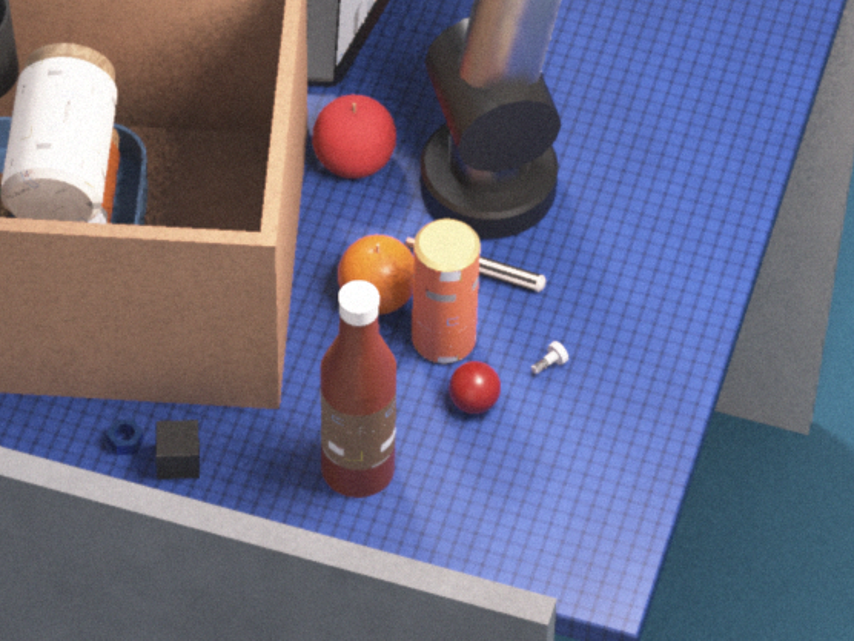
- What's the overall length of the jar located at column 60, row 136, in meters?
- 0.15 metres
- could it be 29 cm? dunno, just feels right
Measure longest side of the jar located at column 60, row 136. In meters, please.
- 0.15 metres
